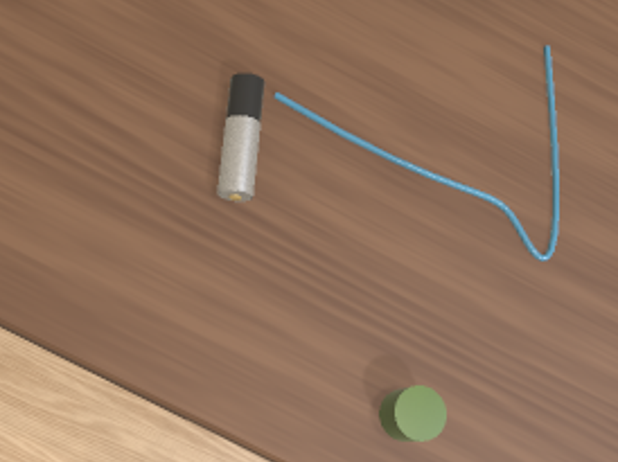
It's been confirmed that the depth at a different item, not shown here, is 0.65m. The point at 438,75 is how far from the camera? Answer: Estimated at 0.469m.
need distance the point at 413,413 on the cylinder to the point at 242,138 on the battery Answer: Straight line: 0.16m.
